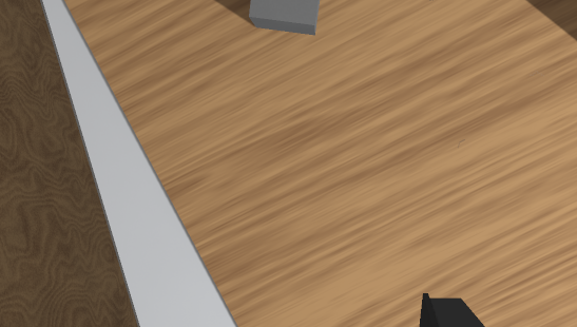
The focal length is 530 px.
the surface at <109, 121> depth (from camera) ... 25.4 cm
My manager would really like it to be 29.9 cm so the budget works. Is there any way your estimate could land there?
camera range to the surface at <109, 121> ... 25.4 cm
